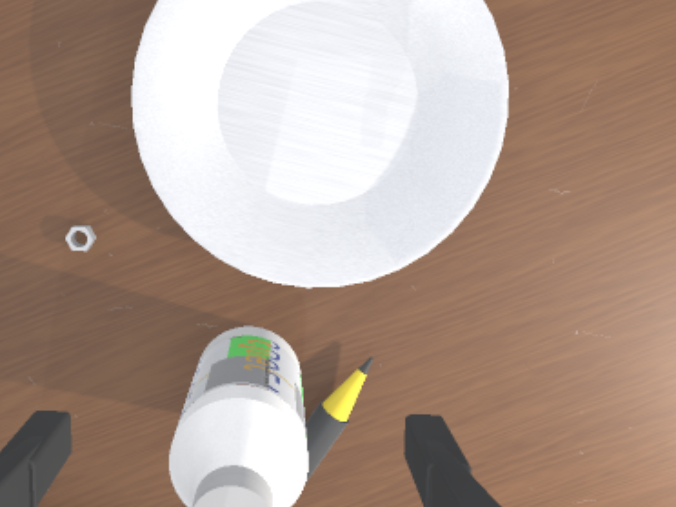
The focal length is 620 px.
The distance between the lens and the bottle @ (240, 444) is 24 centimeters.
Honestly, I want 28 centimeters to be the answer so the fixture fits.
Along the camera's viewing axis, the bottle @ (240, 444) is 24 centimeters out.
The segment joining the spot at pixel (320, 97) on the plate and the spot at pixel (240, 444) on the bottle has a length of 17 centimeters.
